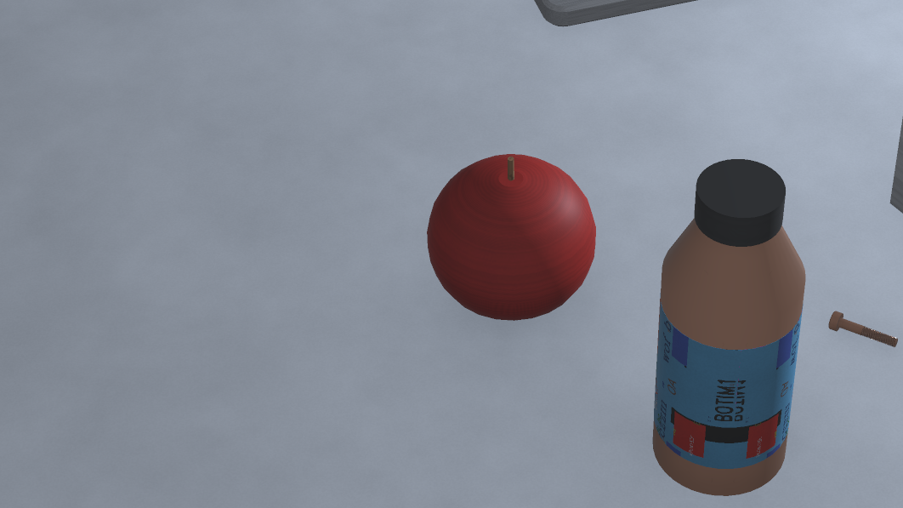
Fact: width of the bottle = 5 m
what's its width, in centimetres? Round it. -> That 5 m doesn't fit this picture. I'd estimate 5 centimetres.
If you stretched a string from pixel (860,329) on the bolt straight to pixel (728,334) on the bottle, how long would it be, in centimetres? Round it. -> 13 centimetres.
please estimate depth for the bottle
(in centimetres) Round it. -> 72 centimetres.
